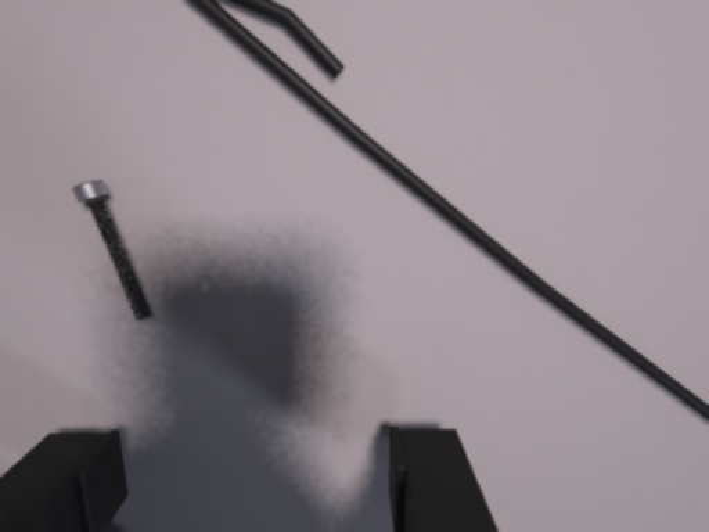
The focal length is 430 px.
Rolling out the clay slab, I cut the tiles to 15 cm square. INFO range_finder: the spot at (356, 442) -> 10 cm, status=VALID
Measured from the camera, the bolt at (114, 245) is 8 cm away.
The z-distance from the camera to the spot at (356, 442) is 10 cm.
